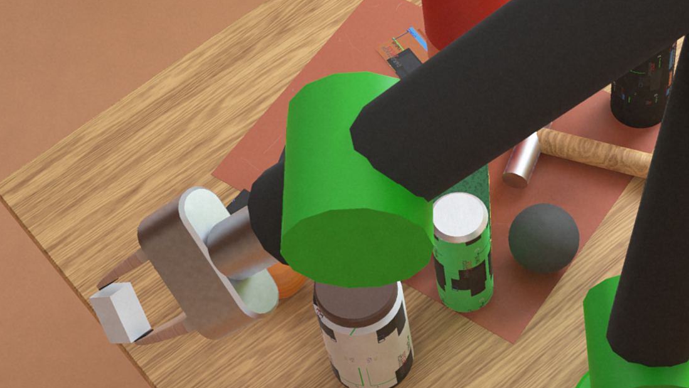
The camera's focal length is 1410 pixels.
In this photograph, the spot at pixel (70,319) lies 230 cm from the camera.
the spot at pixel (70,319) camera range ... 230 cm.
